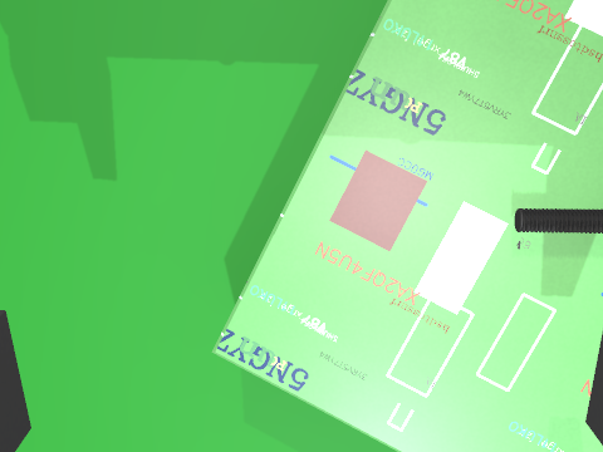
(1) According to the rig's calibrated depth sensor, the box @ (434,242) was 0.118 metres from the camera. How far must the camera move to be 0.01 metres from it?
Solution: 0.108 metres
